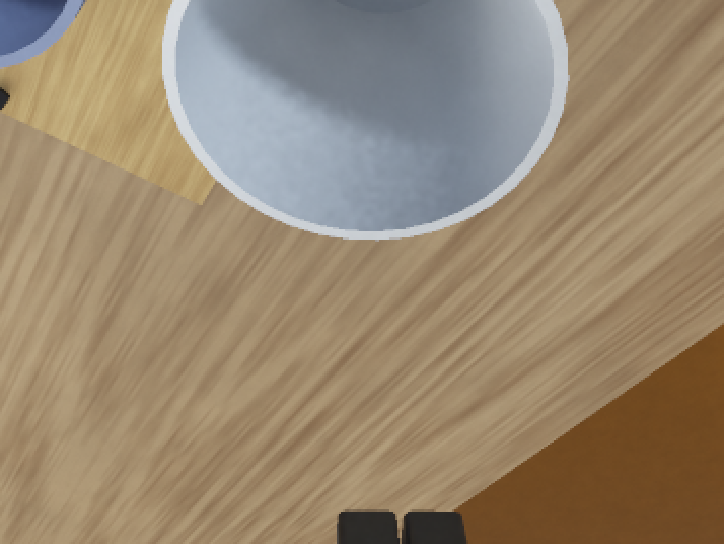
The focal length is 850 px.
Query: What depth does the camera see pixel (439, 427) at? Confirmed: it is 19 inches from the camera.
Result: 19 inches
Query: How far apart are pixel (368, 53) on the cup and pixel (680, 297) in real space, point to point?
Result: Approx. 7.9 inches
